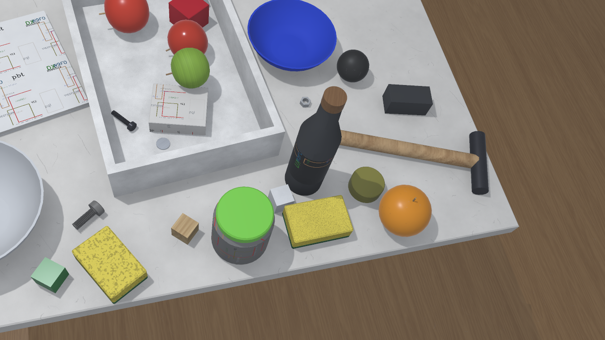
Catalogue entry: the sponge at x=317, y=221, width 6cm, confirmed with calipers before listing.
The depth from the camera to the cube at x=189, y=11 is 88cm.
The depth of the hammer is 87cm.
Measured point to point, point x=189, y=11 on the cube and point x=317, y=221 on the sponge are 39cm apart.
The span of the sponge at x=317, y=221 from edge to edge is 6cm.
